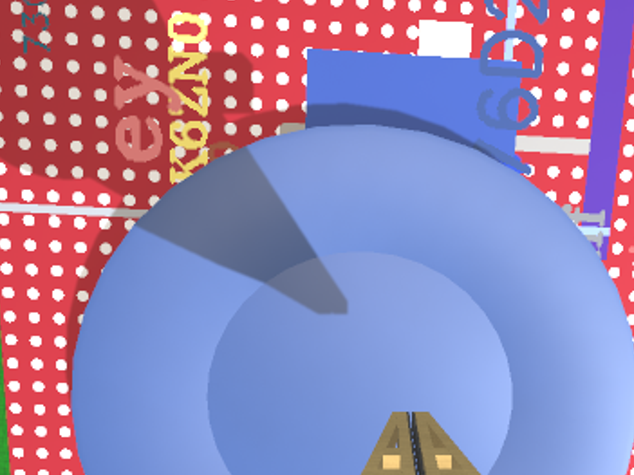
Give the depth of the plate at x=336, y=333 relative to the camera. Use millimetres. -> 180
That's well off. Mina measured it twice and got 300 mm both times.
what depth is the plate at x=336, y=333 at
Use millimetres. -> 300
